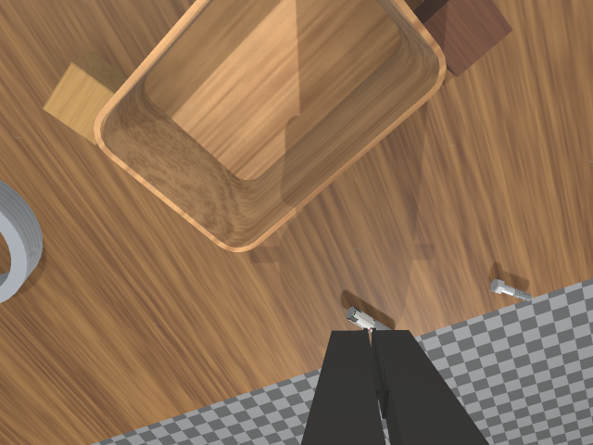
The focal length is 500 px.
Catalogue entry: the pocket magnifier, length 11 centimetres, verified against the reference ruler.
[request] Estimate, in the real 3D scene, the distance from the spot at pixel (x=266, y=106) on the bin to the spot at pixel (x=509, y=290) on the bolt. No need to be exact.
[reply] around 22 centimetres
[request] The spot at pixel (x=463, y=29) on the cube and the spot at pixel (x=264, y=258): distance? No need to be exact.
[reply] around 19 centimetres
